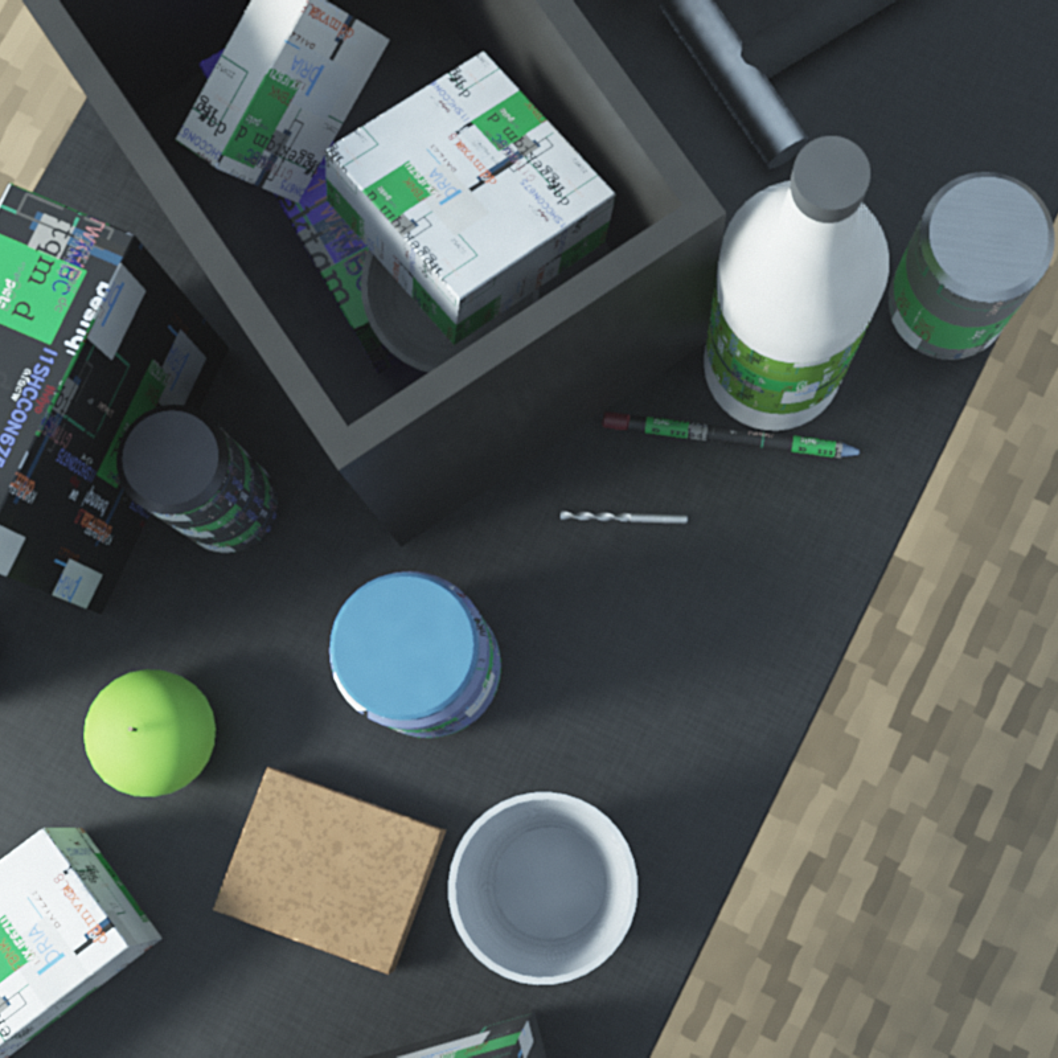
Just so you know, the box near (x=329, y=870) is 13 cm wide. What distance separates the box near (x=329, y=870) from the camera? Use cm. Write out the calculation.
Real size ~ 13.0 cm, as given
Edges: (240, 837), (418, 902)
Size in pixels = sqrt((418 - 240)**2 + (902 - 837)**2) = 189 px
Focal length ~ 1880 px
Depth = focal length * real size / size in pixels = 1880 * 13.0 / 189 = 129.3 cm
